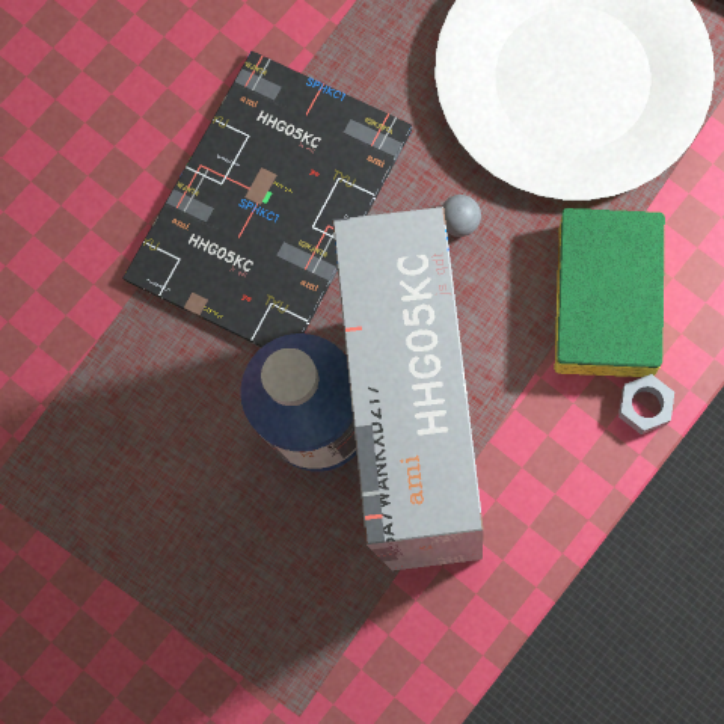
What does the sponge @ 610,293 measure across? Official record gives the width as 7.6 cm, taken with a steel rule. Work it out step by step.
True size = 7.6 cm (your figure)
There's nothing to calculate: the width is 7.6 cm.
